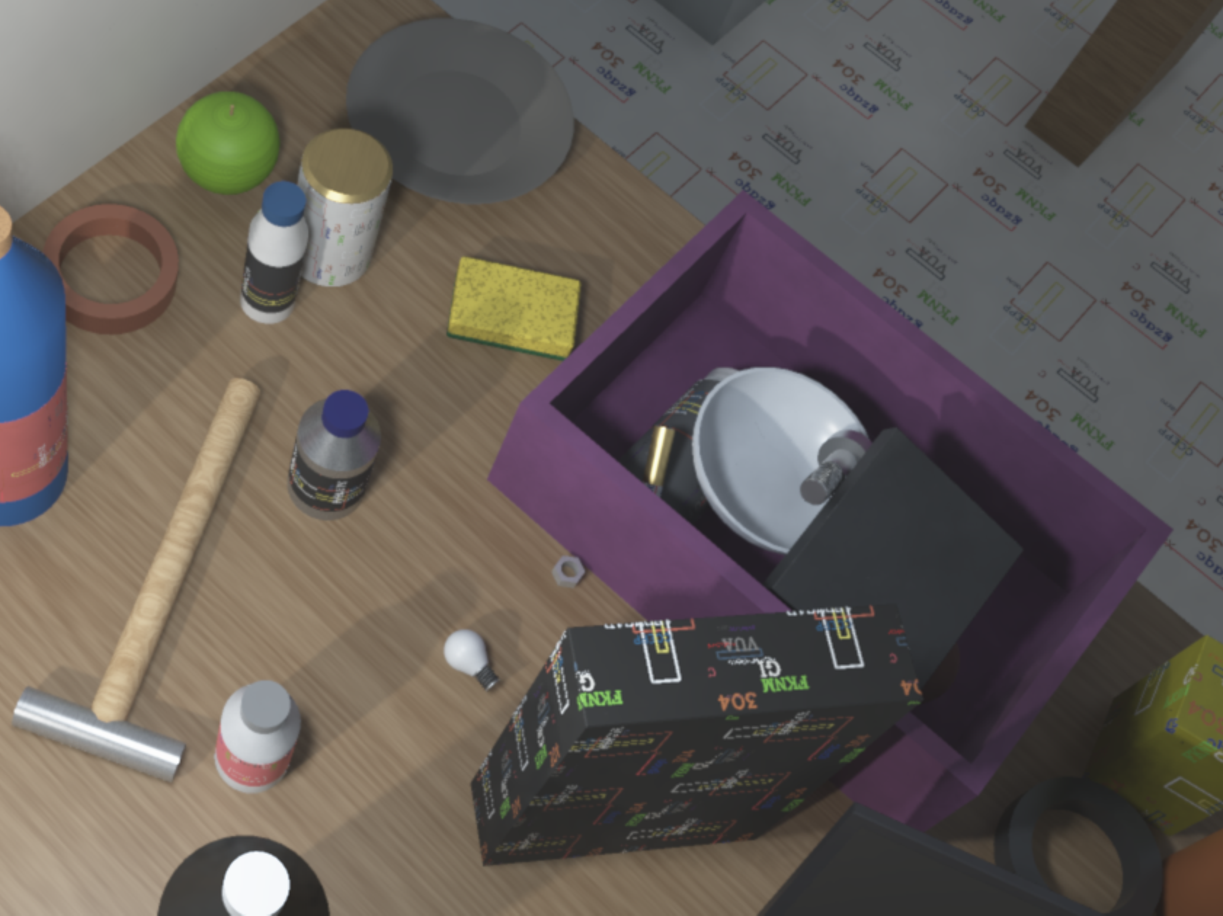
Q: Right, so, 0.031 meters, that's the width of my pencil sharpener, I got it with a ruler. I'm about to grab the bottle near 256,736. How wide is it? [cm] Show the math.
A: Distance from the camera ≈ 112.4 cm
Edge pixels: (220, 727), (294, 745)
Apparent size = √((294 − 220)² + (745 − 727)²) = 76 px
Focal length ≈ 1820 px
Real size = distance from the camera × apparent size ÷ focal length = 112.4 × 76 ÷ 1820 = 4.7 cm
